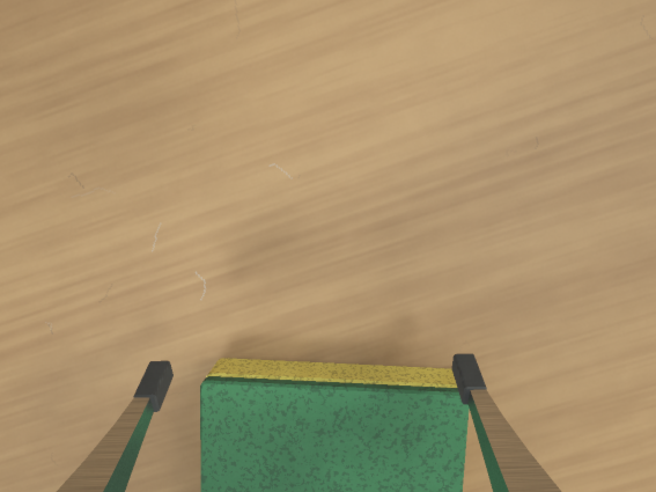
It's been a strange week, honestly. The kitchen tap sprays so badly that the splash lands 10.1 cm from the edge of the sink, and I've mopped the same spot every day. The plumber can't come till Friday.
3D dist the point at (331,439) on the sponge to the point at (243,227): 9.9 cm
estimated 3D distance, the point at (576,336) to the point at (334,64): 16.2 cm
